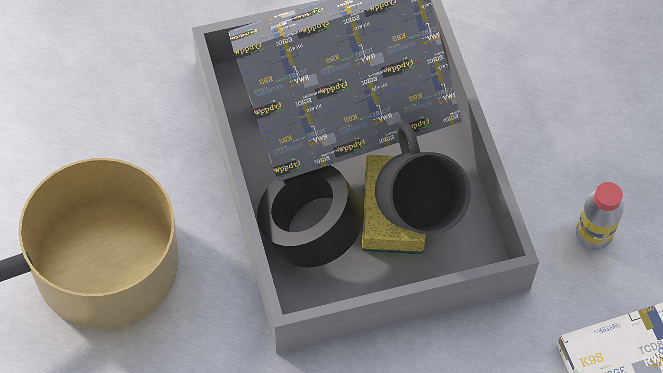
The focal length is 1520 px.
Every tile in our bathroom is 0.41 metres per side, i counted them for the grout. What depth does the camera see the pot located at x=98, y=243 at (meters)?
1.75 metres
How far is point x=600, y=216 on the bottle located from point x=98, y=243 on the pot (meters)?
0.57 metres
